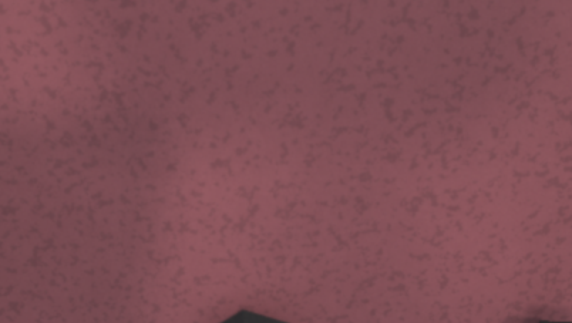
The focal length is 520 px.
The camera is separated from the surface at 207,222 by 8.7 centimetres.
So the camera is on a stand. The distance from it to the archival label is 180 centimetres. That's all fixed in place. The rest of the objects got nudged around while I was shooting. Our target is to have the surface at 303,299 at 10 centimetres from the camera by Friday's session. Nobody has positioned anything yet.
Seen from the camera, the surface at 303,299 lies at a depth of 9.7 centimetres.
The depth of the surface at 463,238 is 9.3 centimetres.
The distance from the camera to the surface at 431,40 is 7.7 centimetres.
